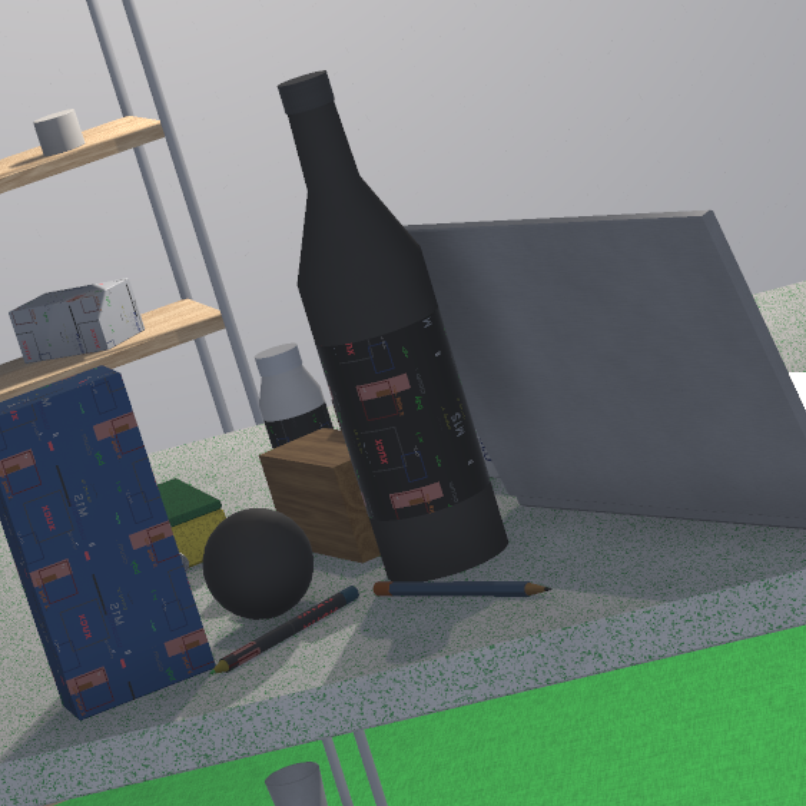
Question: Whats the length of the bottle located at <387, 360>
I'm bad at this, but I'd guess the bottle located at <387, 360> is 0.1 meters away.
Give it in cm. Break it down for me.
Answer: Distance from the camera ≈ 182.2 cm
Opposite edges: (300, 76), (452, 573)
Size in pixels = √((452 - 300)² + (573 - 76)²) = 520 px
Focal length ≈ 3130 px
Actual size = distance from the camera × size in pixels / focal length = 182.2 × 520 / 3130 = 30.3 cm
